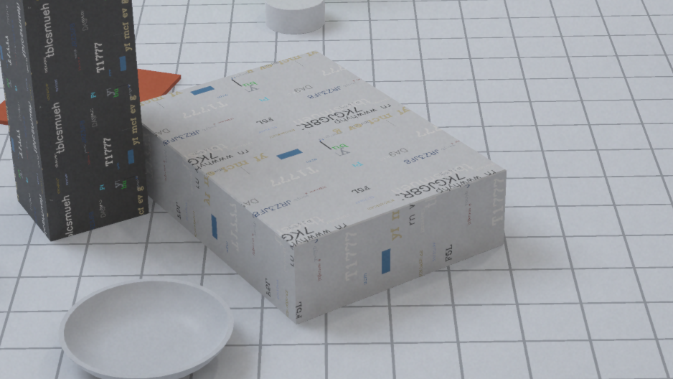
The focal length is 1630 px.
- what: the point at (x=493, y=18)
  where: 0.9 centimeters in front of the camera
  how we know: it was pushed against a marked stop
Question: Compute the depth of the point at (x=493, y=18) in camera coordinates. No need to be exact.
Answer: I think there's been a mix-up: it looks like 132 centimeters, not 0.9 centimeters.

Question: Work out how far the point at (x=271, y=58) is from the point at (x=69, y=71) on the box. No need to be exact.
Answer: 30 centimeters

